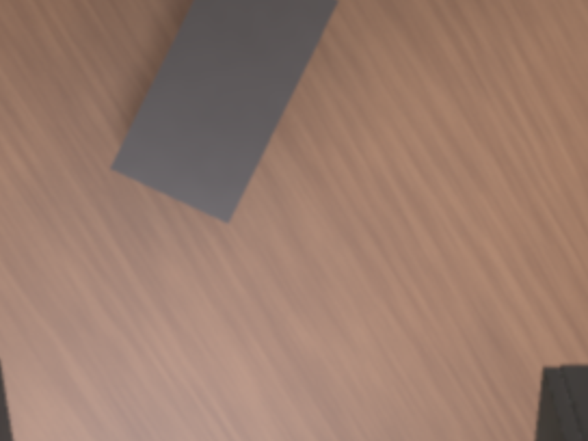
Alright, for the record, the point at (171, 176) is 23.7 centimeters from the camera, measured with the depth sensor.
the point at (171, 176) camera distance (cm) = 23.7
